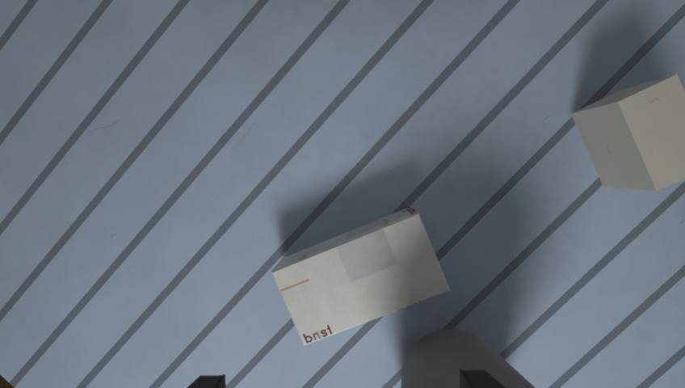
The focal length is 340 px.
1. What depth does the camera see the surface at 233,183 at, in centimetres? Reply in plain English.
Depth: 21.7 centimetres.
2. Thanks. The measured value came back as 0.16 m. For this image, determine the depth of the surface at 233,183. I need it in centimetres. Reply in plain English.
The answer is 16 centimetres.
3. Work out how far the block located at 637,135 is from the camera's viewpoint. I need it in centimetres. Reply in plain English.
12.1 centimetres from the camera.
